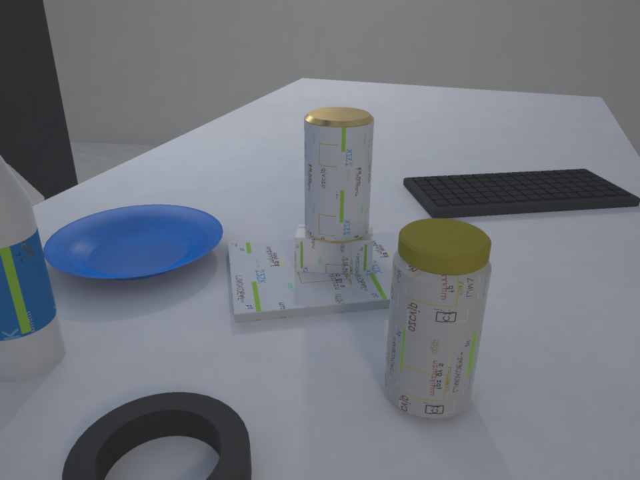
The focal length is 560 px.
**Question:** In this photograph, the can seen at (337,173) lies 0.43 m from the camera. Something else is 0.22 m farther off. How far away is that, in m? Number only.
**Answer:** 0.65

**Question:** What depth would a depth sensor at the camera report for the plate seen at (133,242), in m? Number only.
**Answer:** 0.548

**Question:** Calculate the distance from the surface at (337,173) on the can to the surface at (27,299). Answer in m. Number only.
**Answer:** 0.23

